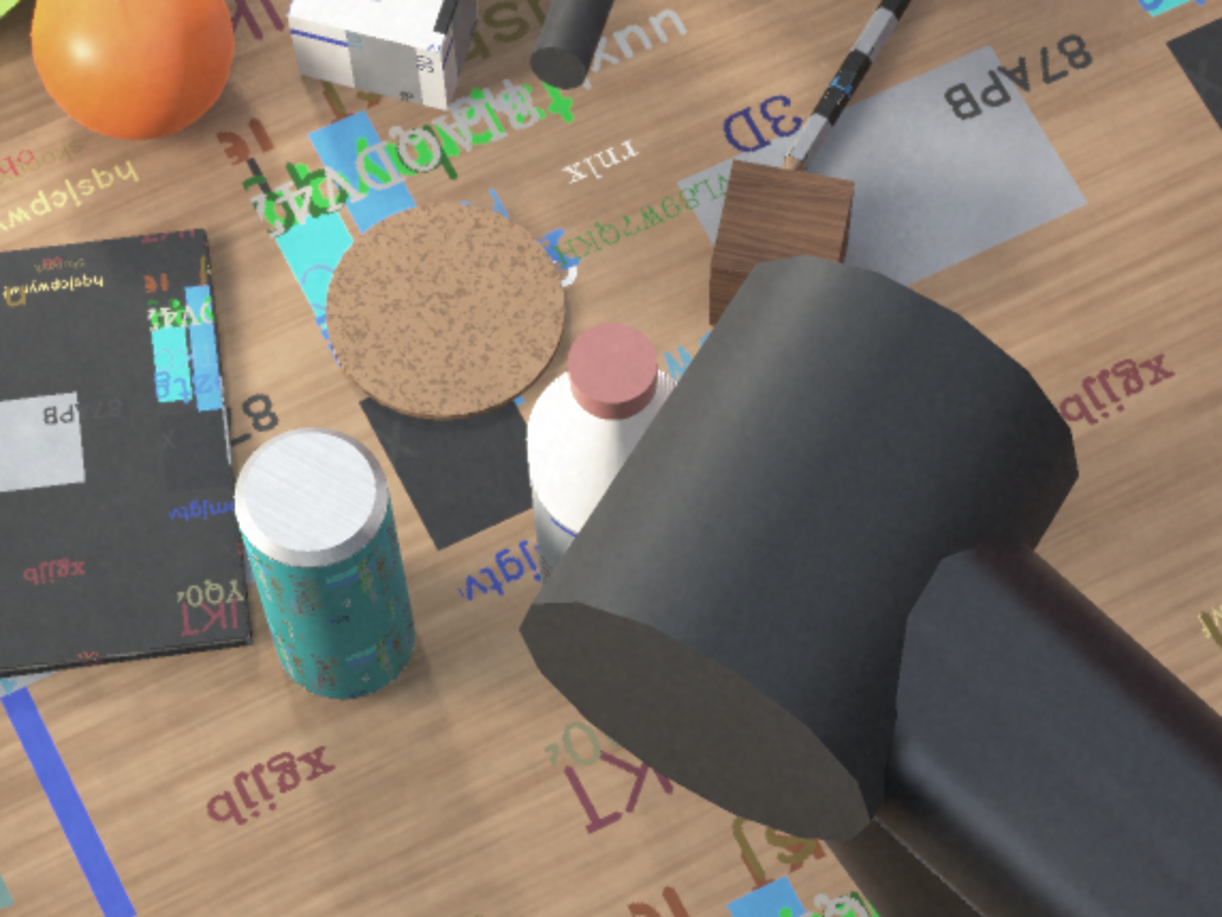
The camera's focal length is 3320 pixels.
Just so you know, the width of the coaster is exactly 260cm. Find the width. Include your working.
260cm can't be right, so I'll go by the picture.
Depth ~ 131.9 cm
Opposite edges: (328, 321), (562, 301)
Apparent size = sqrt((562 - 328)**2 + (321 - 301)**2) = 235 px
True size = depth * apparent size / focal length = 131.9 * 235 / 3320 = 9.3 cm
